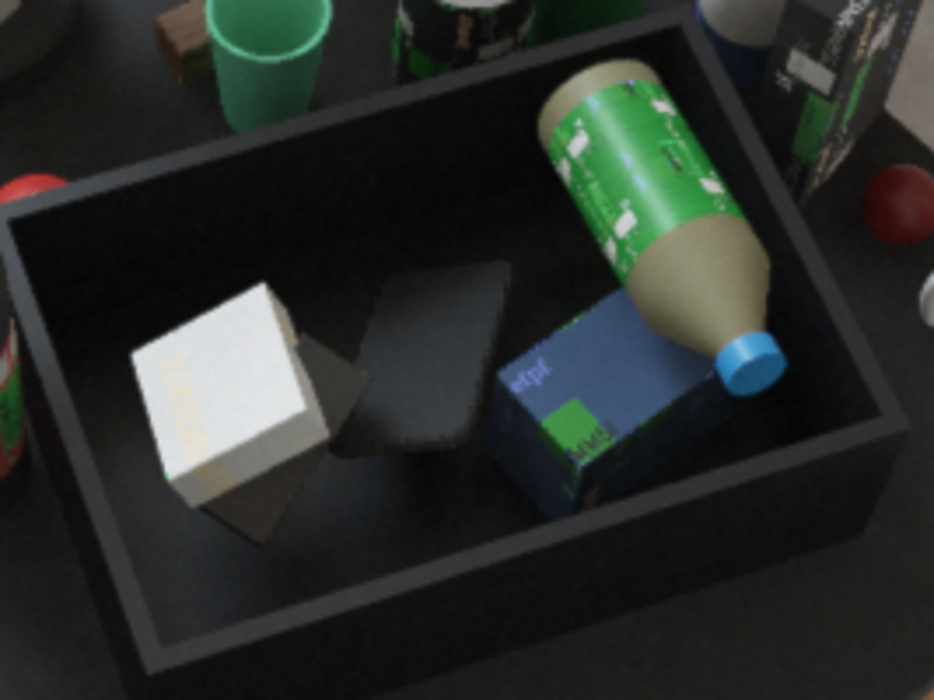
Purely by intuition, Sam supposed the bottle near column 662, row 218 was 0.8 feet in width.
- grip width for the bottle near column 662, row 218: 0.2 feet
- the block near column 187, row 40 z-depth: 5.1 feet
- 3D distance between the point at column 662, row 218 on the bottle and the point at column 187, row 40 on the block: 1 foot
